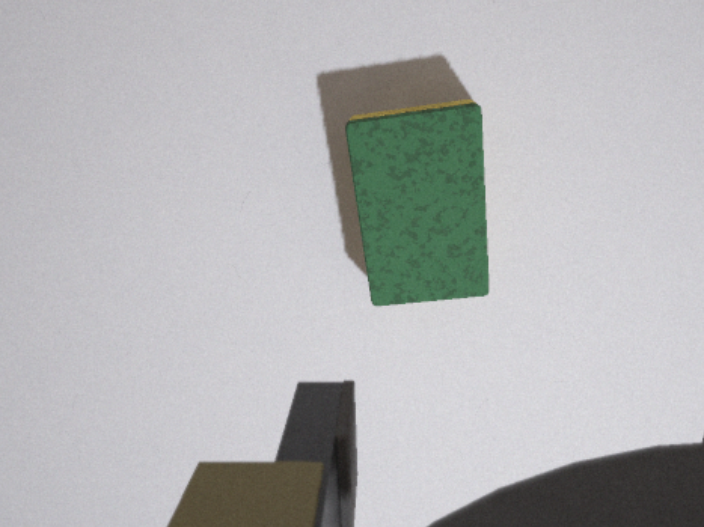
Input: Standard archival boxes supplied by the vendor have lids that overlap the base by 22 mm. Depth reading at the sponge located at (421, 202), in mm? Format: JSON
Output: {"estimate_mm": 261}
